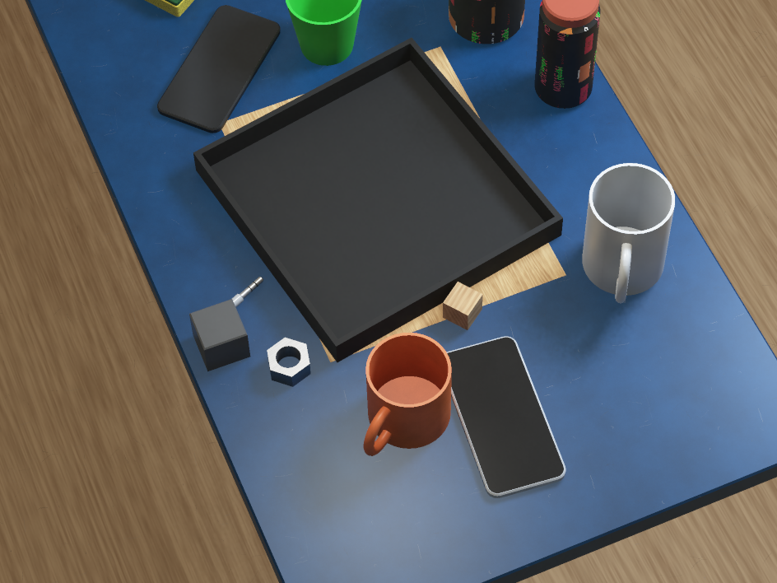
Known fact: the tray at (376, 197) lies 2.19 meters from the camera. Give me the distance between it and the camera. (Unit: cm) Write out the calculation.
Distance ≈ 219.0 cm (as stated)
No estimate is needed, so the answer is 219.0 cm.
